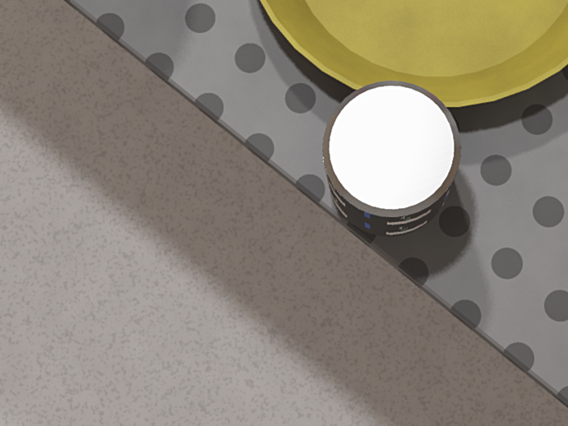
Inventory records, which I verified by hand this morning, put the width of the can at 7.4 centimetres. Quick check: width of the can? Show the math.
True span = 7.4 cm (from the question)
No estimate is needed, so the answer is 7.4 cm.
